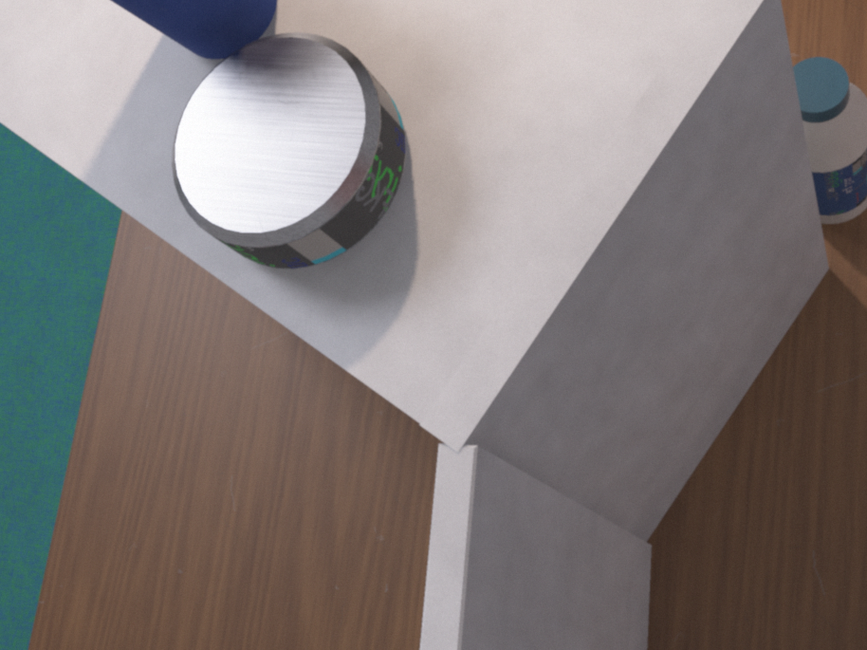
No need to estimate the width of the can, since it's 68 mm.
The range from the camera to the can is 369 mm.
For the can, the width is 68 mm.
